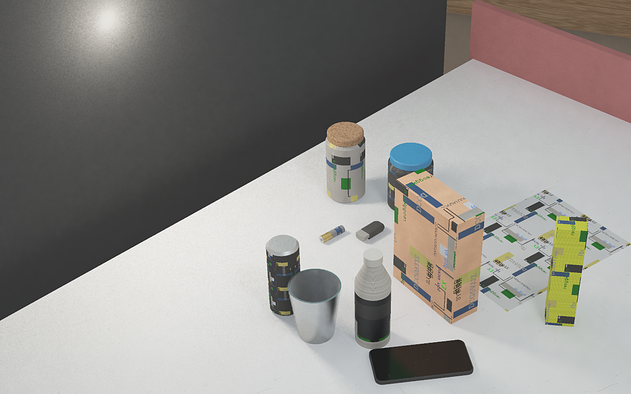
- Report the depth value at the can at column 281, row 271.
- 1.71 m.
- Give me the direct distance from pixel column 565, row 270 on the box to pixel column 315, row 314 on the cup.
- 0.39 m.
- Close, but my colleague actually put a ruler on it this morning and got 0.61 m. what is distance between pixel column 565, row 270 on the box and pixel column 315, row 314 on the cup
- 0.61 m.
